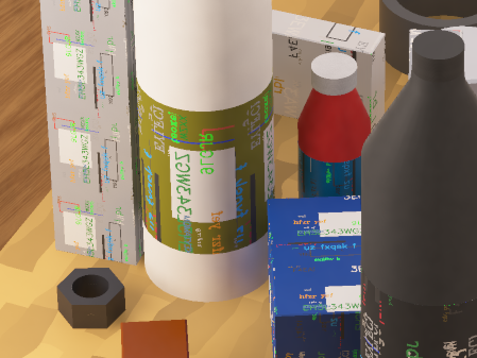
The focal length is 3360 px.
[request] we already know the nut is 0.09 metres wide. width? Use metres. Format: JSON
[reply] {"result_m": 0.09}
